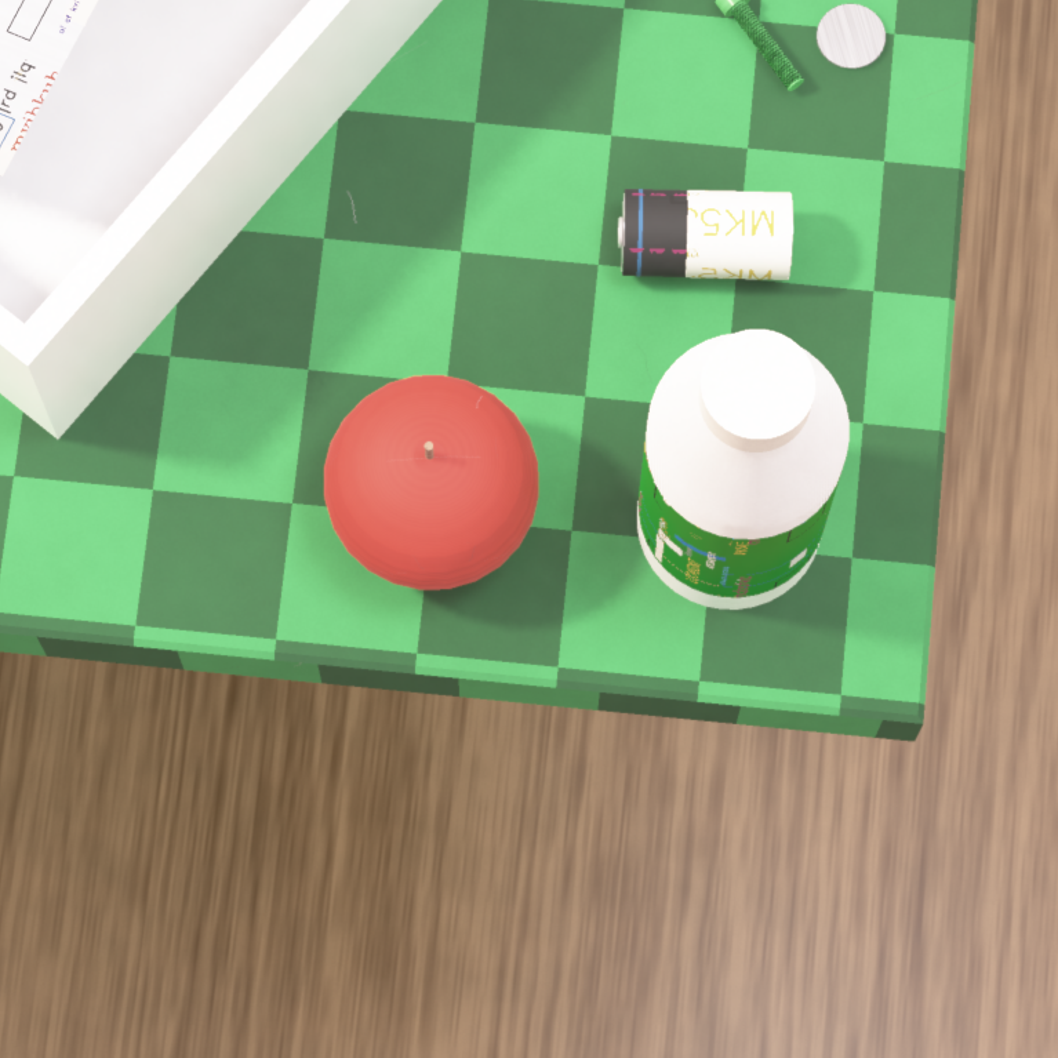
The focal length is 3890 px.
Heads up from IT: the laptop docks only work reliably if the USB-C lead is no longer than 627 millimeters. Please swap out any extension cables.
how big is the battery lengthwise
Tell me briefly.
Probably 51 millimeters.
